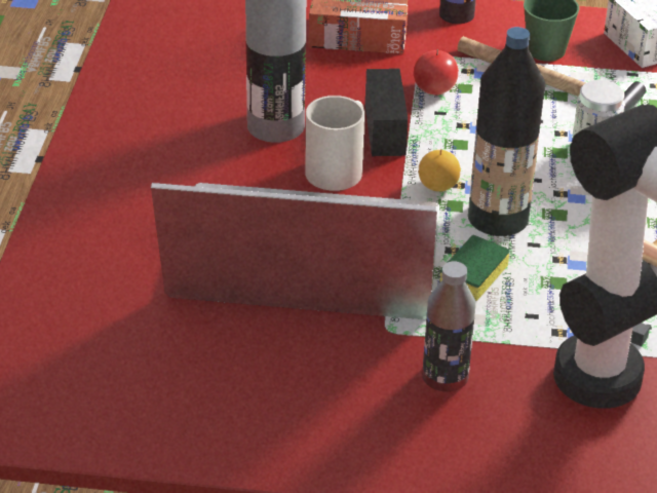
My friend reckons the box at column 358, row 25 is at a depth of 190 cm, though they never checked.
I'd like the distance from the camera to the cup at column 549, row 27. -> 267 cm
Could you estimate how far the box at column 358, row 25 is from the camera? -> 270 cm
